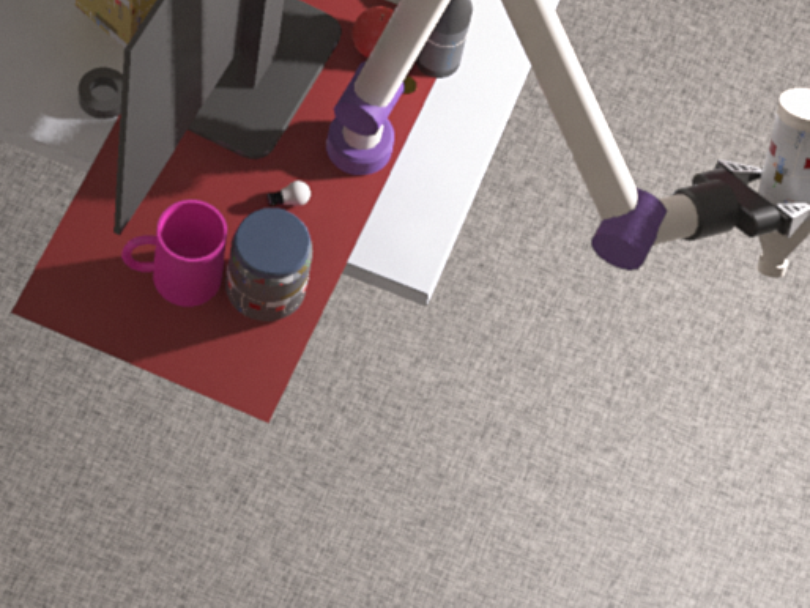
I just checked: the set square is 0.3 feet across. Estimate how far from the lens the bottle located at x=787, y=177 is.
10.1 feet.

